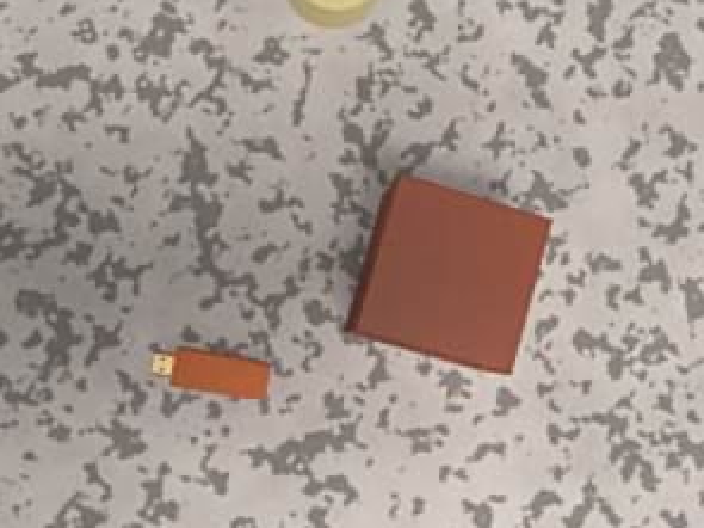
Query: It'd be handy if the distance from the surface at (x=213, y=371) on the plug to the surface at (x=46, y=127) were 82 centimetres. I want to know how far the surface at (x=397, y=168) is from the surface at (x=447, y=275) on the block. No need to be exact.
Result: 7 centimetres.
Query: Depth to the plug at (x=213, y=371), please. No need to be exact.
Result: 35 centimetres.
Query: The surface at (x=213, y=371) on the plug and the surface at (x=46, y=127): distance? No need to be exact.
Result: 10 centimetres.
